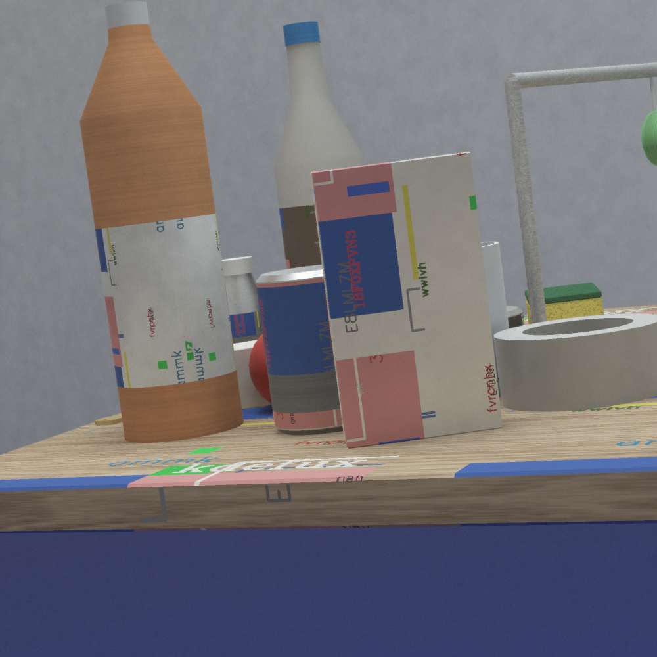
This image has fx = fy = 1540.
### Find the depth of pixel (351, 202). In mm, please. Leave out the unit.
953

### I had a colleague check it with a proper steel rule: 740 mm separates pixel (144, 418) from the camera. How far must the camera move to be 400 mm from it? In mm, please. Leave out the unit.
340

